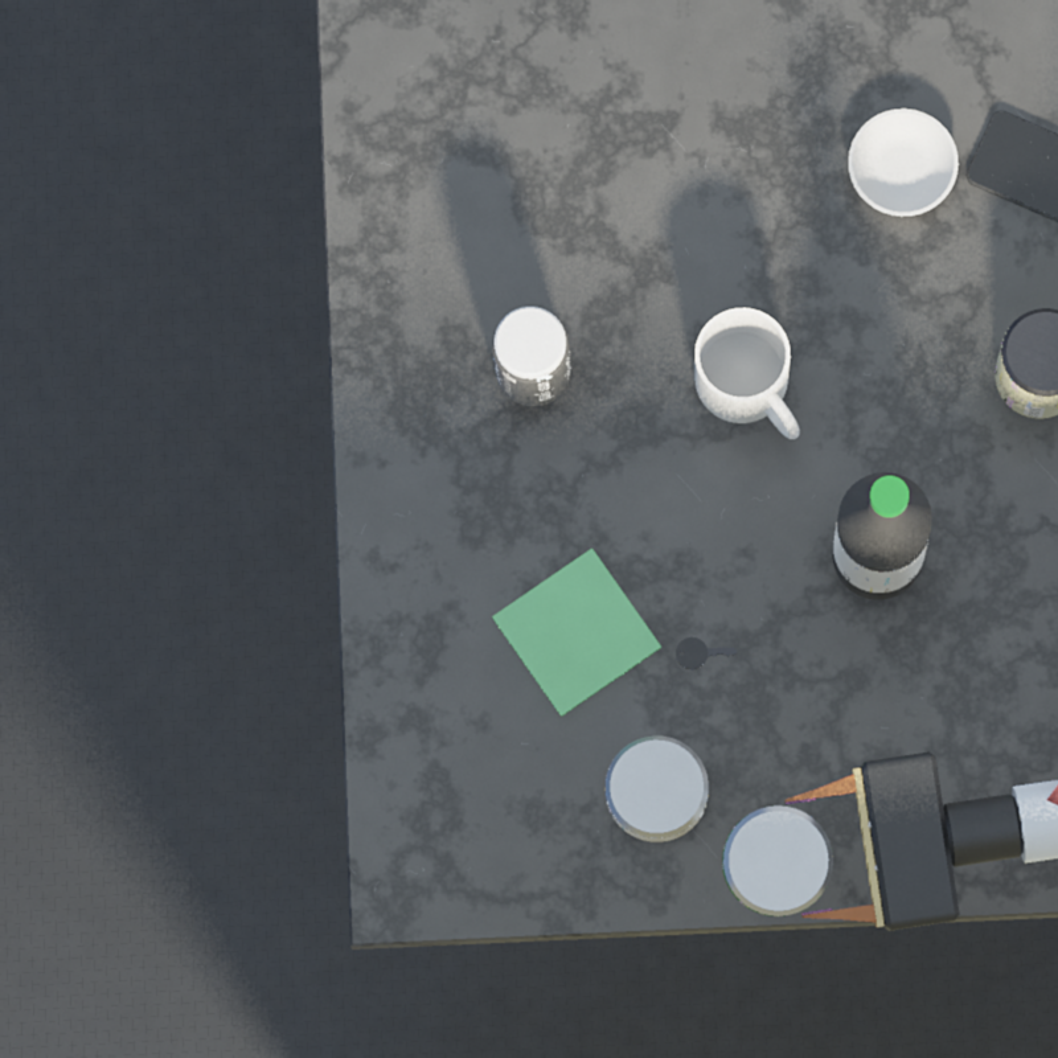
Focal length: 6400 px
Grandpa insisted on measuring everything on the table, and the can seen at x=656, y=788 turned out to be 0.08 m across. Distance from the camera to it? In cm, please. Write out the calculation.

Real size = 8.0 cm, as given
Edge pixels: (606, 789), (708, 789)
Size in pixels = 708 - 606 = 102 px
Distance from the camera = focal length * real size / size in pixels = 6400 * 8.0 / 102 = 502.0 cm
